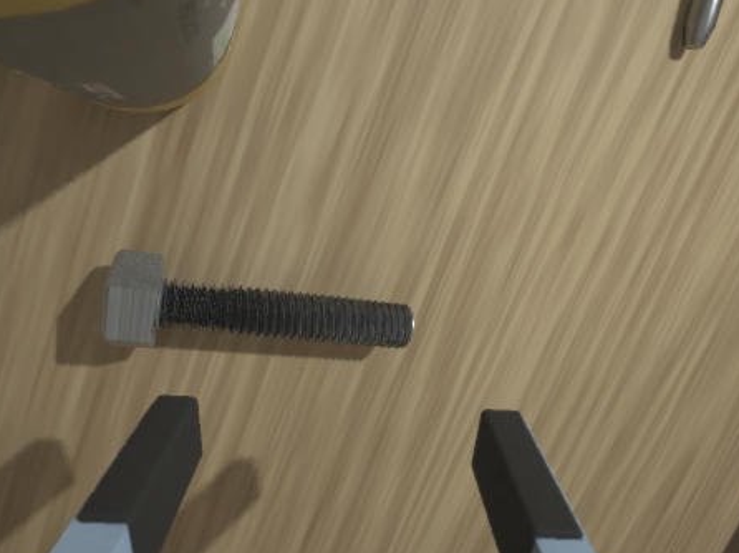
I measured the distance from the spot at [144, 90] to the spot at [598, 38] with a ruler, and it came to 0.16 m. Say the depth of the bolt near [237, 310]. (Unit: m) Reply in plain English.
It's 0.13 m away.

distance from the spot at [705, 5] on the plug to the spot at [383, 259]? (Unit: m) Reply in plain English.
Straight line: 0.15 m.

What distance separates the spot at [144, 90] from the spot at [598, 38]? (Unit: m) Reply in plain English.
0.16 m

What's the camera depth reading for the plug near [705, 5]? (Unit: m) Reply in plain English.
0.17 m from the camera.

